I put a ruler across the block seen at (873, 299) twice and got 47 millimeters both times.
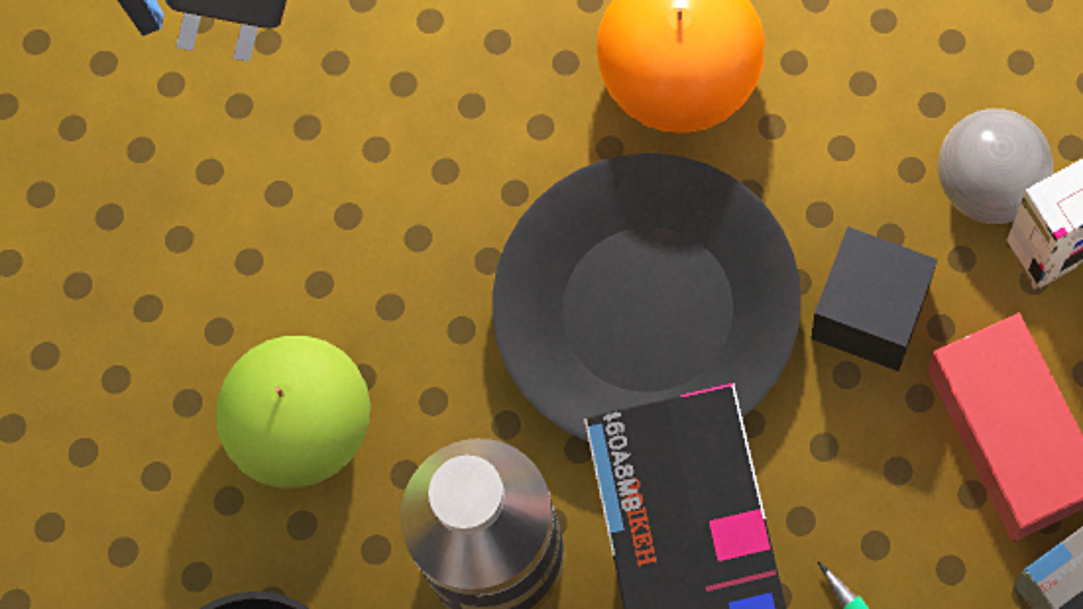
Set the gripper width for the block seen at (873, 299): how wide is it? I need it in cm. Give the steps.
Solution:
True span = 4.7 cm (given)
Answer: 4.7 cm
